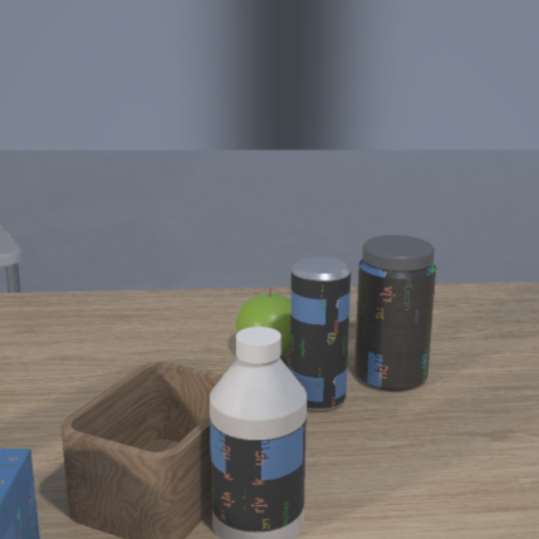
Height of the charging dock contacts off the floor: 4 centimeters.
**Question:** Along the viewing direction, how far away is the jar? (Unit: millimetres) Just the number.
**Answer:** 749

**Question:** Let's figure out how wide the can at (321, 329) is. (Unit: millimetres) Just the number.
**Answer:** 51

